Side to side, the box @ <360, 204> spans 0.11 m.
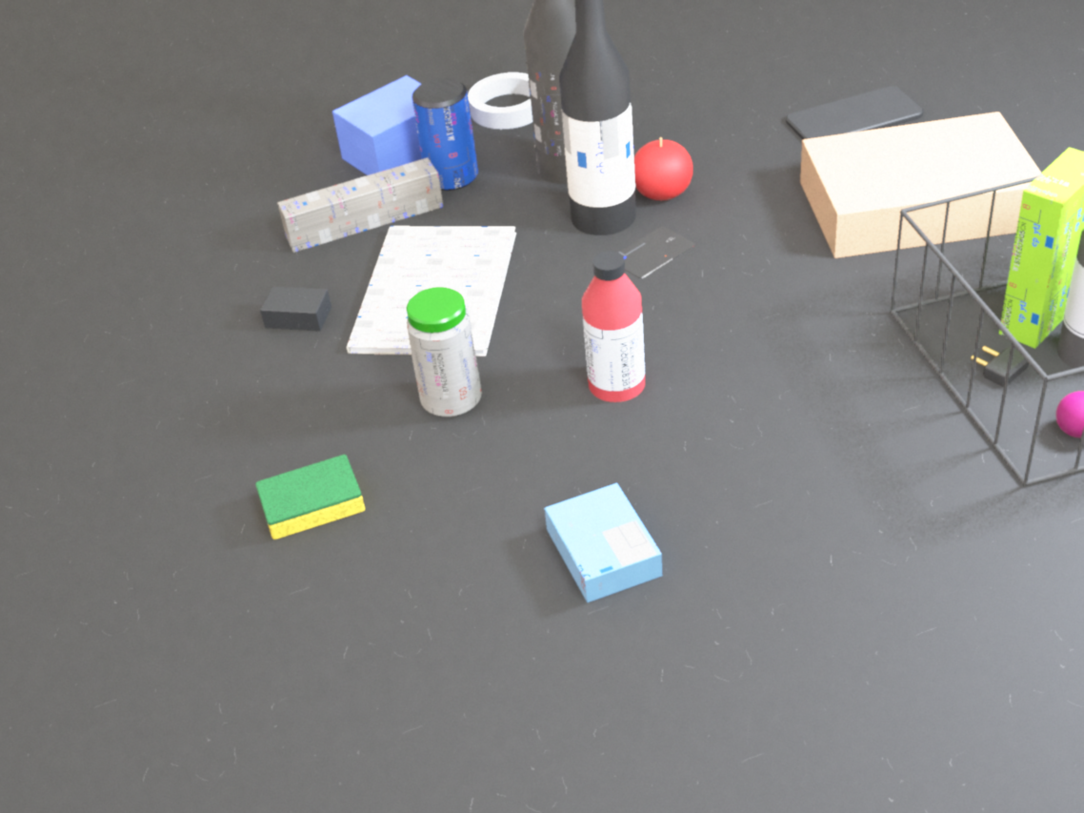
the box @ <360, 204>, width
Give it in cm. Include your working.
Real size = 11.0 cm (given)
So the width is 11.0 cm.
